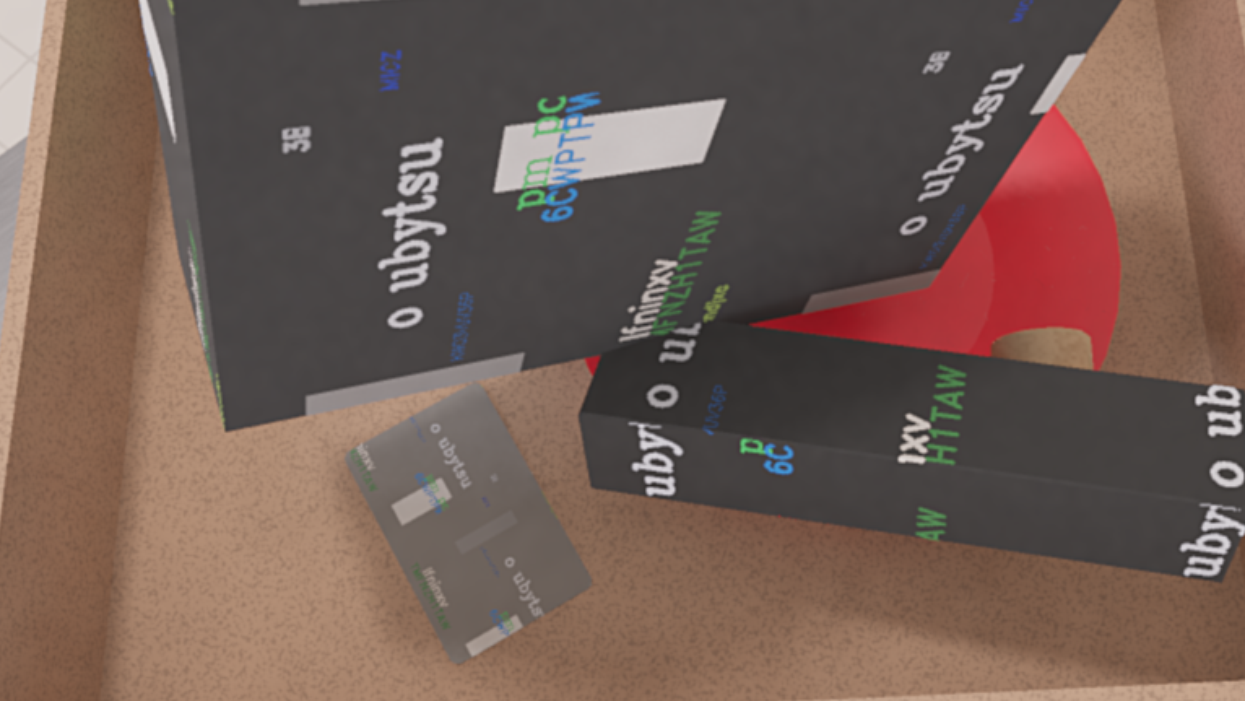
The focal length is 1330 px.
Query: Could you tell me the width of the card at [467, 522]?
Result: 2.1 inches
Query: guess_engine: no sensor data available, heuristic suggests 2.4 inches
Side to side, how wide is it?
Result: 2.1 inches
